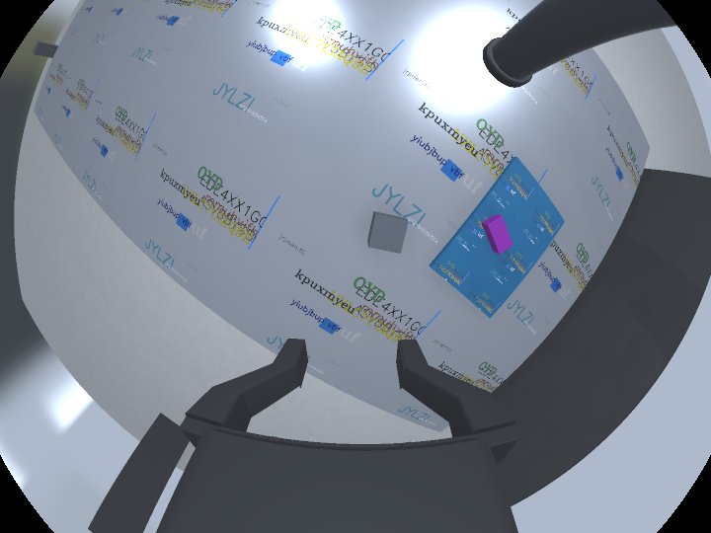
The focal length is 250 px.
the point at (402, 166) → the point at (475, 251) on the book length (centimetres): 16.6
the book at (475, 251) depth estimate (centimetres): 34.9
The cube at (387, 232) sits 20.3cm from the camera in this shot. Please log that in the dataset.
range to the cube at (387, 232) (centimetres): 20.3
